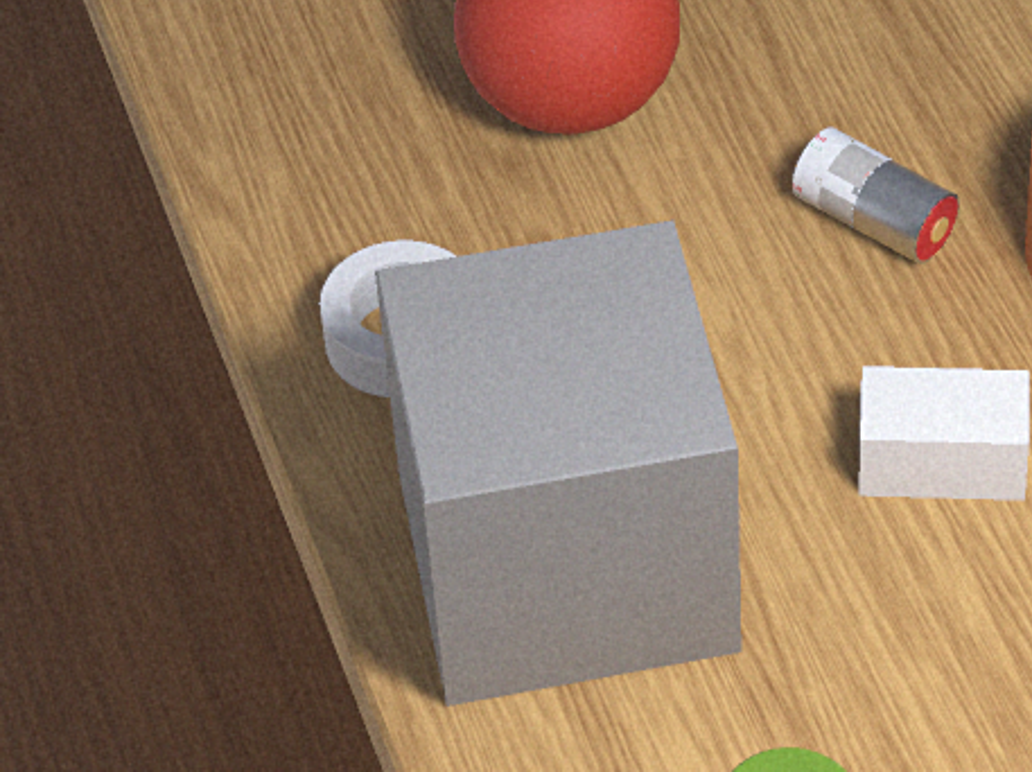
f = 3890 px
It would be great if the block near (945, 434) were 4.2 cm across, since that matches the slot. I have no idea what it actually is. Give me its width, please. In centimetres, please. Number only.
5.1

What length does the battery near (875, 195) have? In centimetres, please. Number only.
5.5

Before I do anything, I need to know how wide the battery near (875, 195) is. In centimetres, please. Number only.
2.6

